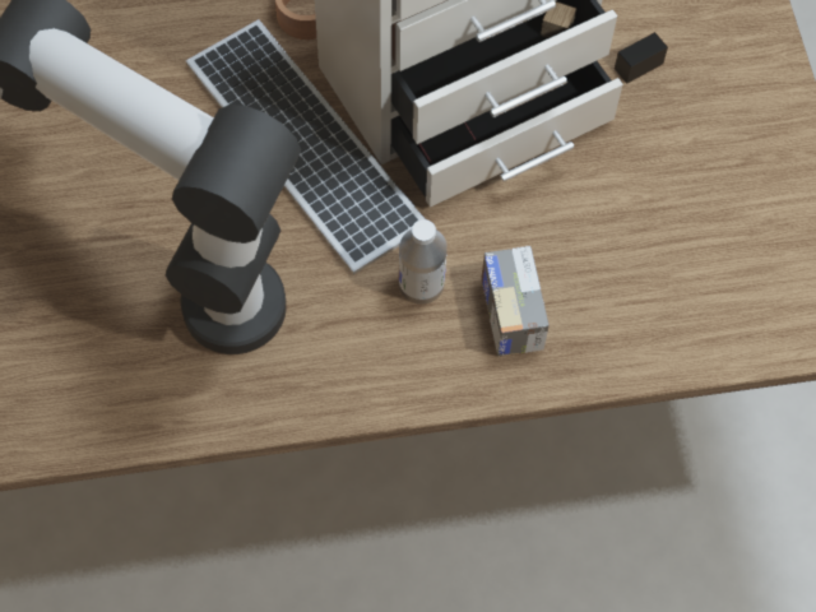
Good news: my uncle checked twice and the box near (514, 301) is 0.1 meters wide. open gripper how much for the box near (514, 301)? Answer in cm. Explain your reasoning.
Physical span = 10.0 cm (as stated)
So the width is 10.0 cm.
